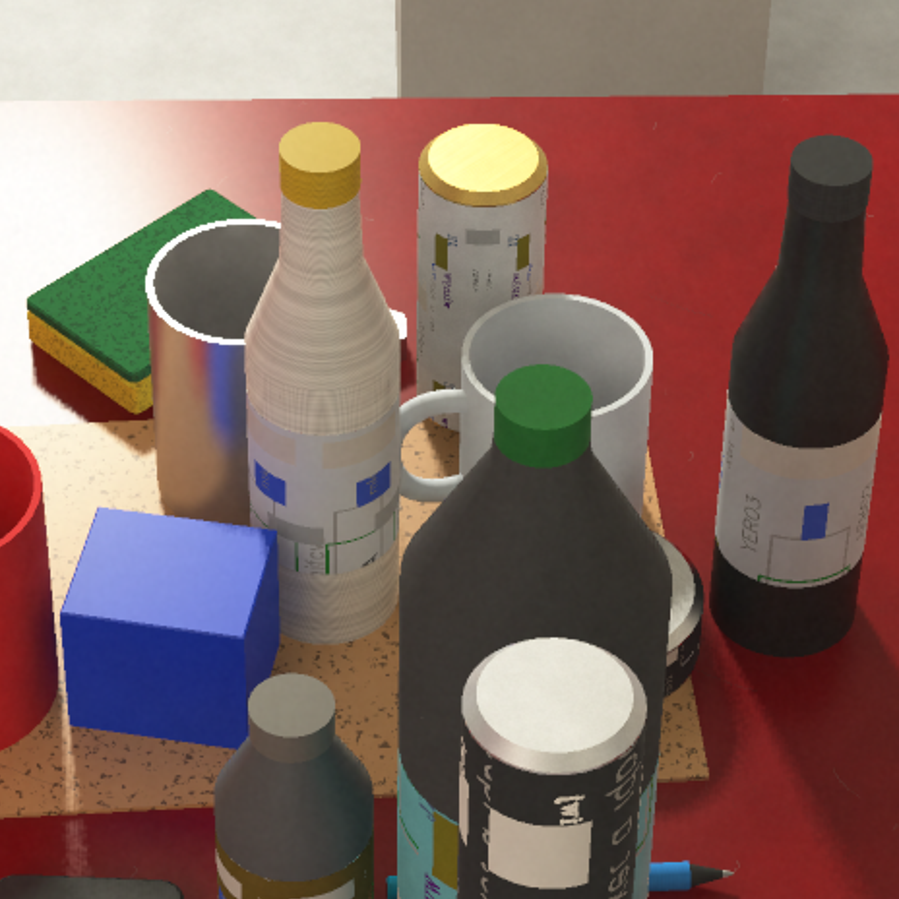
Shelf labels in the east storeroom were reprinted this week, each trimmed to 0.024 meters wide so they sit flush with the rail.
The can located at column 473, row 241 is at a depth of 1.46 meters.
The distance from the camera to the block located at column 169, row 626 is 1.37 meters.
